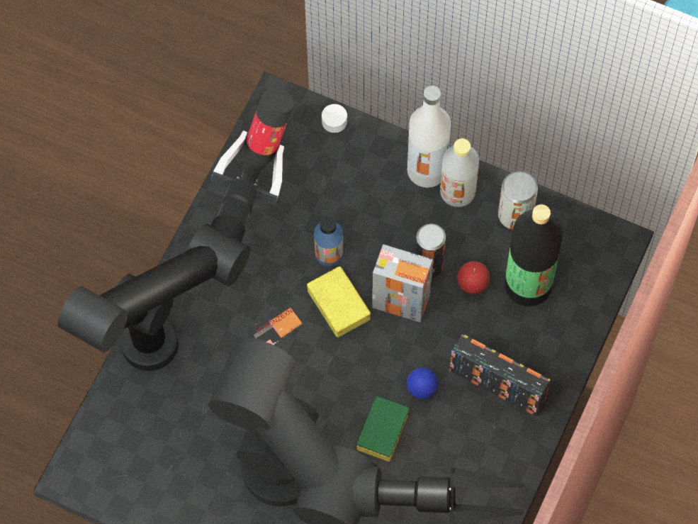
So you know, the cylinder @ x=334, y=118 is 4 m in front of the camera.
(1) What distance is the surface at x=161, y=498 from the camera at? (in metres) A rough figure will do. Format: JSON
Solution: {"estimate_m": 3.7}
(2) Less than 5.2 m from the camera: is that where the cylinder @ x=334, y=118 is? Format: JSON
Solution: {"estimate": true}
